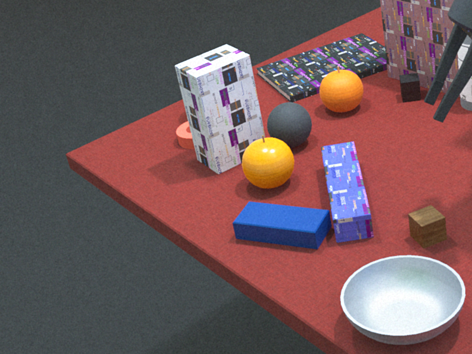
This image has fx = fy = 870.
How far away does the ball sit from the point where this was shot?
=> Around 124.6 centimeters
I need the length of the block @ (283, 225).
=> Around 11.9 centimeters
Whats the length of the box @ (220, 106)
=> Around 16.7 centimeters
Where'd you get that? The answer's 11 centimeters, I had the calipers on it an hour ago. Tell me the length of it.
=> 11 centimeters
